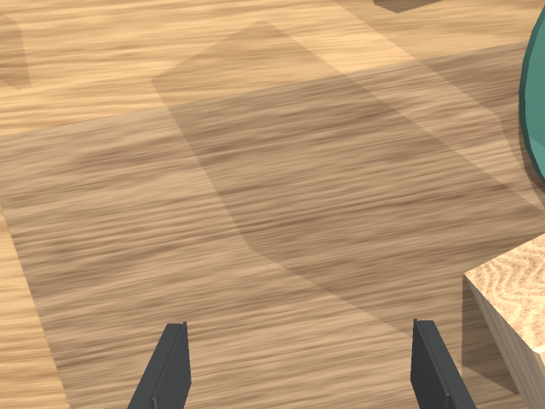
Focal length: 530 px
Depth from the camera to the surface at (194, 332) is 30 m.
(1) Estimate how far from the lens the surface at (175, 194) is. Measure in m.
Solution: approx. 0.159 m
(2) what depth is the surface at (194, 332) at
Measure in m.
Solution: That 30 m doesn't fit this picture. I'd estimate 0.171 m.
